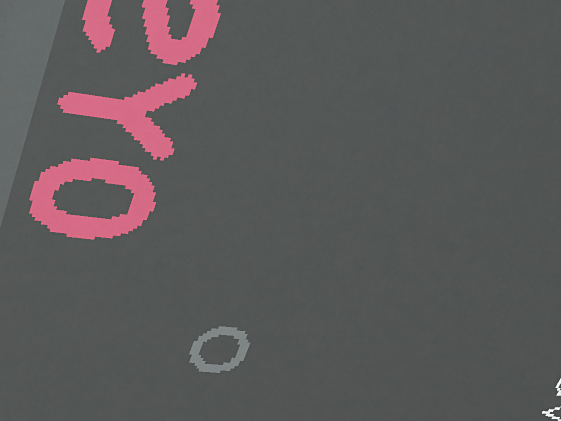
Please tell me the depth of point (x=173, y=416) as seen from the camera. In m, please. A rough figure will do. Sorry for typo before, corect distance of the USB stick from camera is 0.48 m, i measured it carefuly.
0.13 m from the camera.
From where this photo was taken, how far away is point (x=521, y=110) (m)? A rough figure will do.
I'd say 0.13 m.
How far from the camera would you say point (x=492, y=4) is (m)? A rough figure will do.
Its depth is about 0.12 m.
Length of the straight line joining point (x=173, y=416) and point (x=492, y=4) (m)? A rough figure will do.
Looks like 0.05 m.
